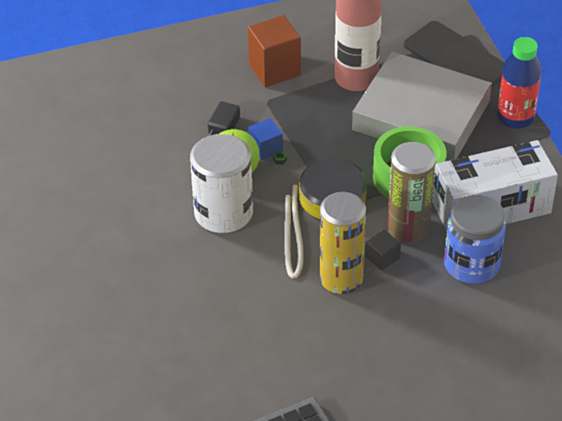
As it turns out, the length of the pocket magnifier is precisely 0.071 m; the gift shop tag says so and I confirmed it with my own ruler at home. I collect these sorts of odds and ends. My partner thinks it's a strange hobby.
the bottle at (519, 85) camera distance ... 2.12 m
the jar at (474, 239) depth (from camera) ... 1.94 m
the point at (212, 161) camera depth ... 1.99 m
